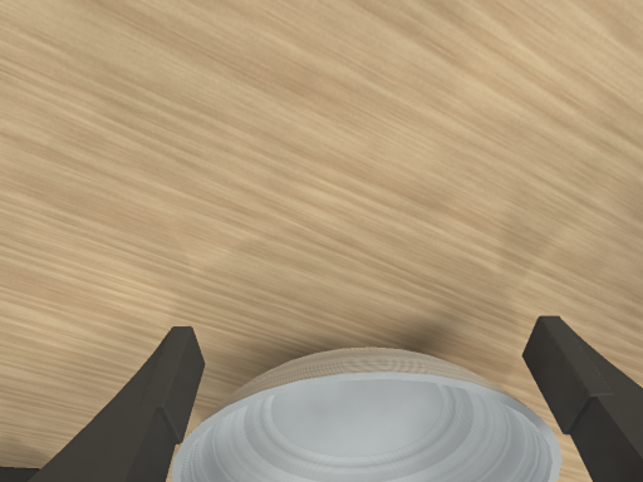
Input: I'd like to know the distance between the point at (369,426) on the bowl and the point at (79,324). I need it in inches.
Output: 5 inches
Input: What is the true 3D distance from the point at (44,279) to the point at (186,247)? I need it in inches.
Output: 2 inches
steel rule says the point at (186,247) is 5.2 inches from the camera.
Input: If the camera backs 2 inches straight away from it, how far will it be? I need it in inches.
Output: 7.2 inches
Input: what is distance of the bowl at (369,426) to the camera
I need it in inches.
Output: 7.3 inches
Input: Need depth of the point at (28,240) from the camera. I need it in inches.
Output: 5.1 inches
